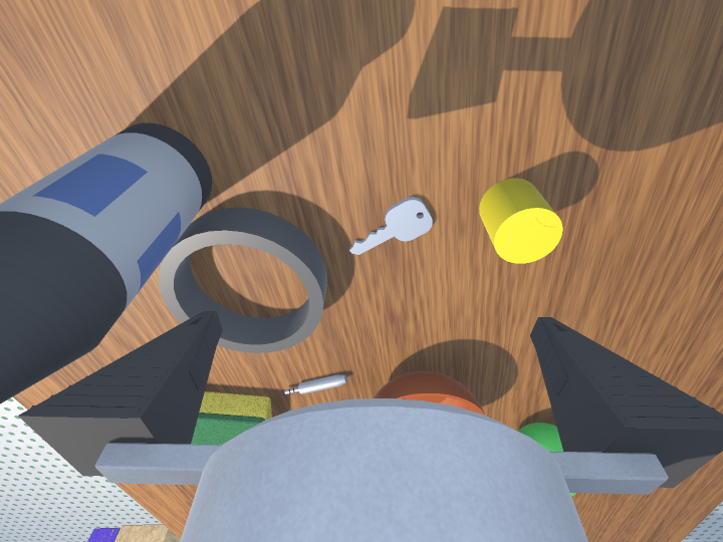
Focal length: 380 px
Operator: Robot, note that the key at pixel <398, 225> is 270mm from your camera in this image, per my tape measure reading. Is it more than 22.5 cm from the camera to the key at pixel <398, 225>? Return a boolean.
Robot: True
